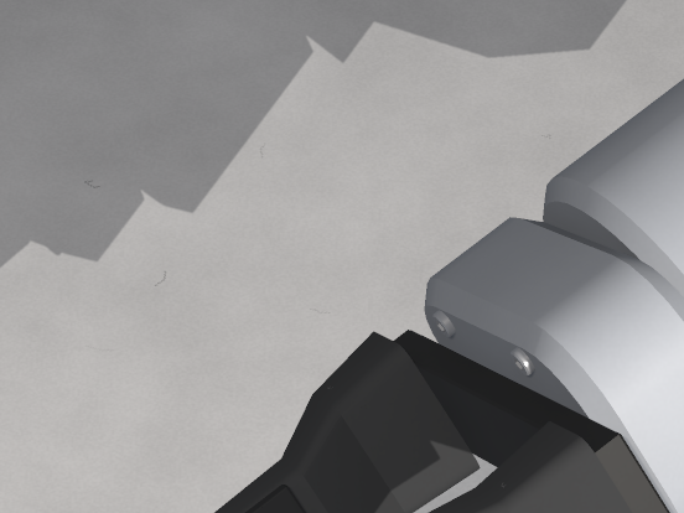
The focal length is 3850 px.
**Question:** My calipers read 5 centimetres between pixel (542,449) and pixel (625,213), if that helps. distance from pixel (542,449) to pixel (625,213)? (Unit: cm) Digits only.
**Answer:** 5

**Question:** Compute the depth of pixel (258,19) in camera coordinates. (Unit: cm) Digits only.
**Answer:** 97.4

